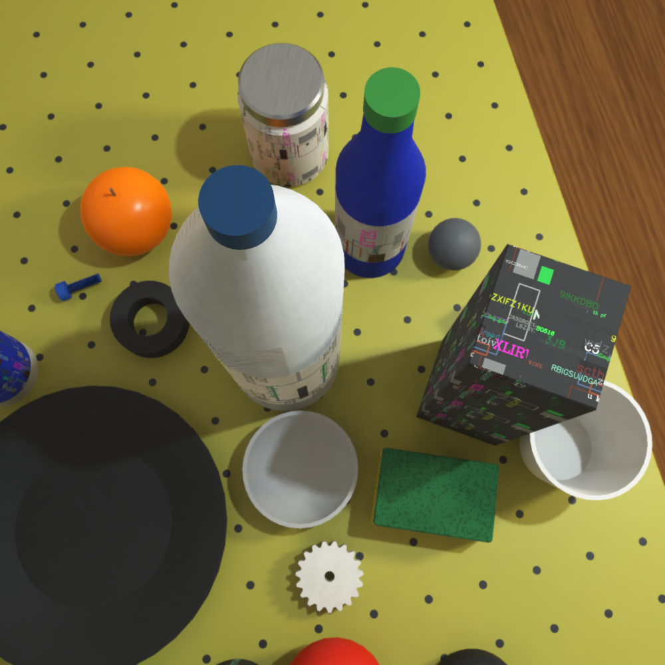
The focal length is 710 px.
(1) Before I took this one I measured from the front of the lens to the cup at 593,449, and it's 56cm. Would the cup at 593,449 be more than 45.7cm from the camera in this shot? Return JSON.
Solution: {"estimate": true}
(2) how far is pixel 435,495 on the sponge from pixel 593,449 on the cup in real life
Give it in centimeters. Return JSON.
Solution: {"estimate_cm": 13.8}
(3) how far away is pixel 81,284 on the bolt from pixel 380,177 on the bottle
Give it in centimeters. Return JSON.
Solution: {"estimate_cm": 28.5}
